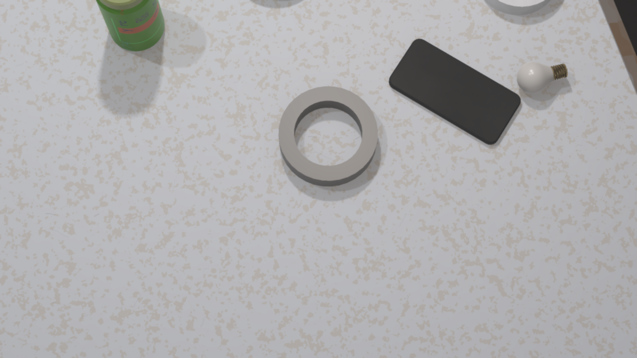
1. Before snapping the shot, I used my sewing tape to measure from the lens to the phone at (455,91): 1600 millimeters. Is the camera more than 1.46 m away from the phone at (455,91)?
Yes
